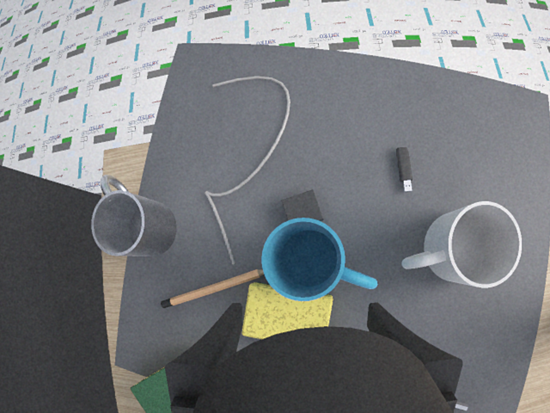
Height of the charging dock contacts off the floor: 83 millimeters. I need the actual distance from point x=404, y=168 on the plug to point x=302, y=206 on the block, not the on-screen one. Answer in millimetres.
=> 120 millimeters
